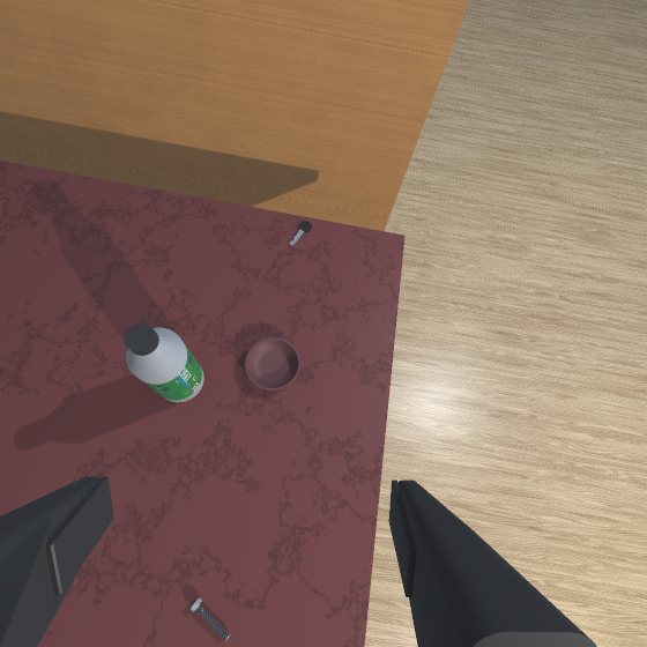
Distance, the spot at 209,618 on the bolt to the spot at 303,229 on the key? 539 mm
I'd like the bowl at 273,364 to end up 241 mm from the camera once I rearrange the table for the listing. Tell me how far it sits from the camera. 570 mm
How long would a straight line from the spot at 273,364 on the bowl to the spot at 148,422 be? 180 mm
